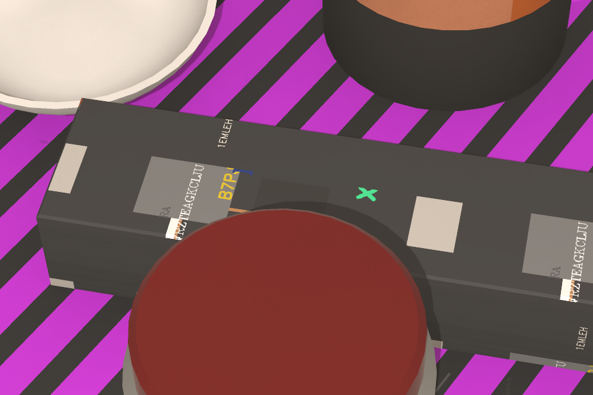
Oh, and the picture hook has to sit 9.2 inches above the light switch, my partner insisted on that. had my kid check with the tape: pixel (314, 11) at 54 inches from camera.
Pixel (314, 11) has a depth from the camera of 54 inches.
